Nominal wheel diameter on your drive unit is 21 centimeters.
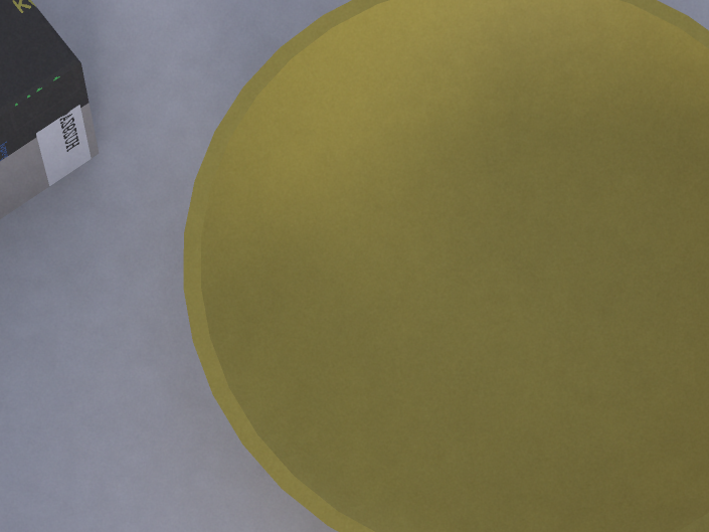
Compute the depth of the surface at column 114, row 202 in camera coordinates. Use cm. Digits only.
39.9
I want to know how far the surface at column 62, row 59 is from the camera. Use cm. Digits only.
36.6
